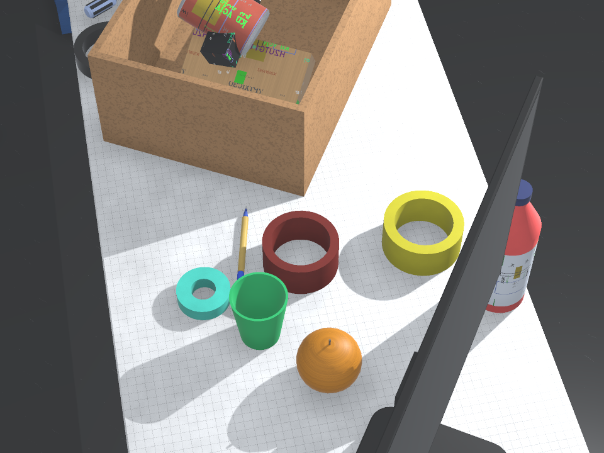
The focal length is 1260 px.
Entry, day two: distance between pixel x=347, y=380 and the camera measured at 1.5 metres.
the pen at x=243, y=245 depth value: 1.7 metres.
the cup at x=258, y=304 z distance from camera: 1.6 metres.
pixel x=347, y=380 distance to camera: 1.5 metres.
